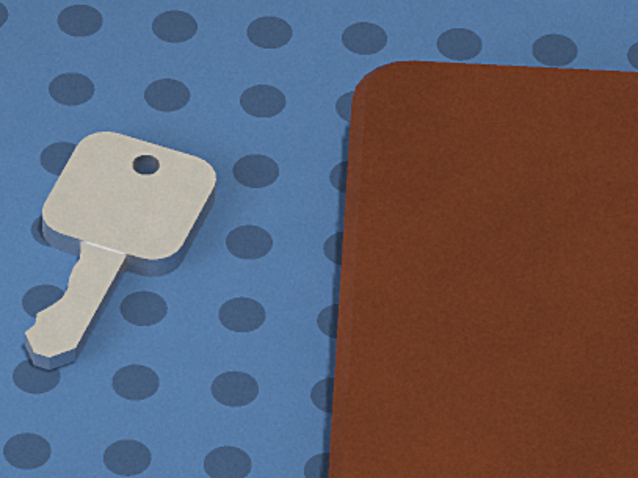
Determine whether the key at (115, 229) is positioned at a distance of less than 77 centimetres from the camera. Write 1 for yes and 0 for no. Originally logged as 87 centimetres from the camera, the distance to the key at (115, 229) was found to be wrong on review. 0.
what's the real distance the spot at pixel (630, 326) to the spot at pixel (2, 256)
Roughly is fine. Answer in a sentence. I'd say 9 centimetres.
